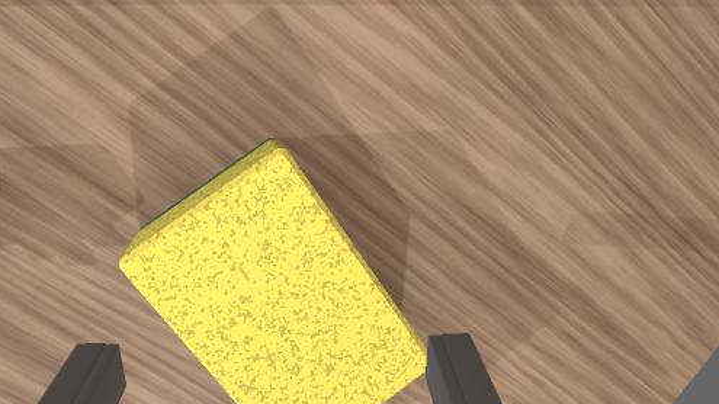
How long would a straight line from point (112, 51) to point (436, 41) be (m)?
0.129 m.

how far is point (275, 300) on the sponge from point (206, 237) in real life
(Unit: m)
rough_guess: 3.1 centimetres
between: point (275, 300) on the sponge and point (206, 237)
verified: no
0.033 m.

